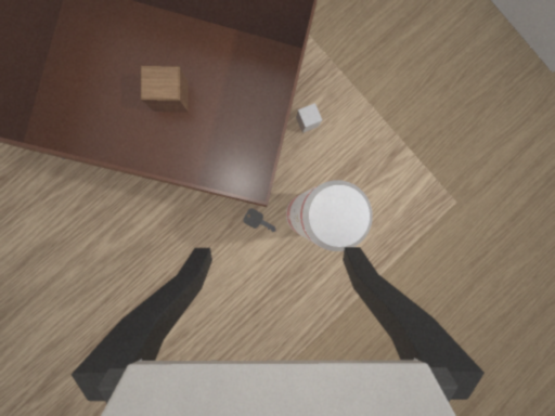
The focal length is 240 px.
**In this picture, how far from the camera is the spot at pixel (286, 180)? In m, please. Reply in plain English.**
Estimated at 0.308 metres.

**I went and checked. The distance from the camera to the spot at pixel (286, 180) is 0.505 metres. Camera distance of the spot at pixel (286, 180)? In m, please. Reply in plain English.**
0.505 metres, going by the figure you gave.

